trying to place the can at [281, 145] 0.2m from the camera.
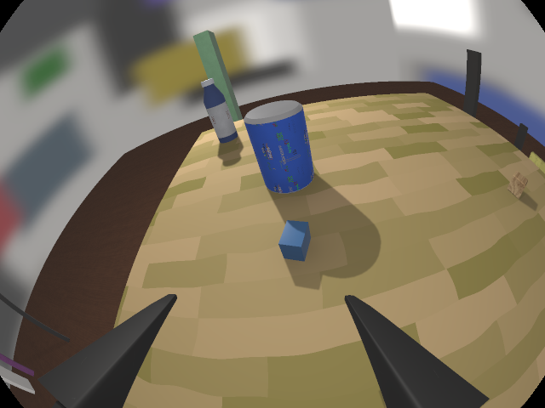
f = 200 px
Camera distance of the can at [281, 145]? 0.219m.
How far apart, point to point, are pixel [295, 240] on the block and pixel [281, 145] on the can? 0.107m.
